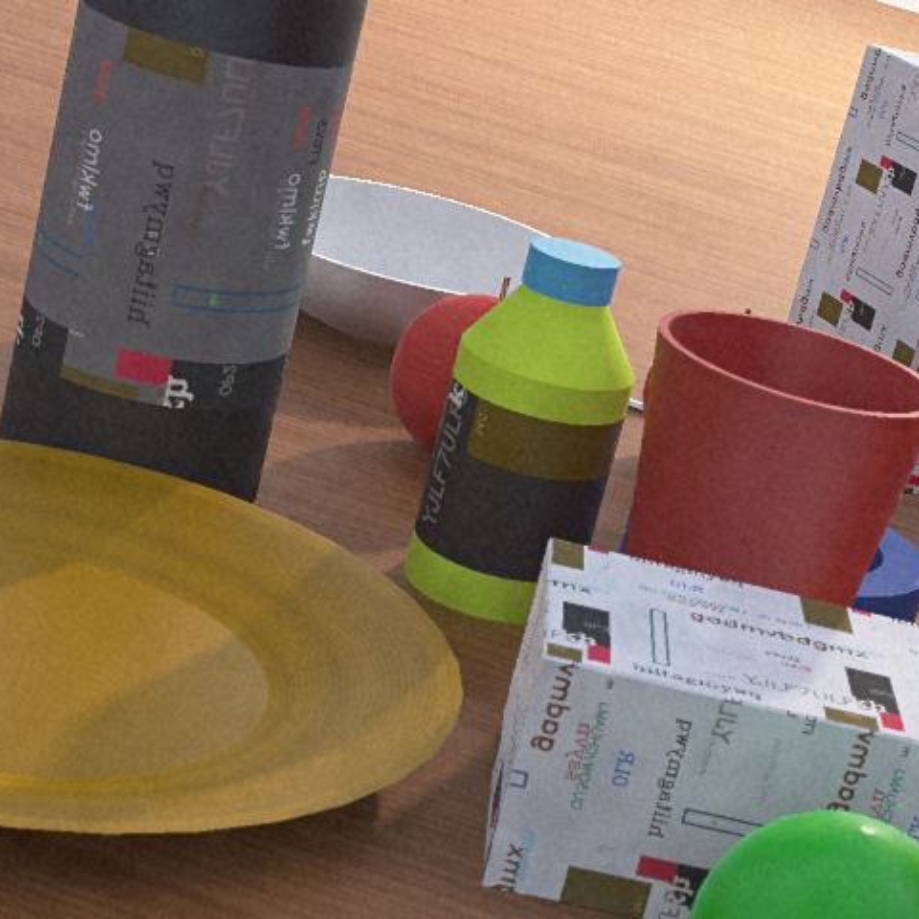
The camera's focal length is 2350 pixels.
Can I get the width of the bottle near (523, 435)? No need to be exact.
0.06 metres
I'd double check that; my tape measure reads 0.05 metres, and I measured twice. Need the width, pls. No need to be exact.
0.05 metres
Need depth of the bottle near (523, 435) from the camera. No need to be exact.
0.67 metres
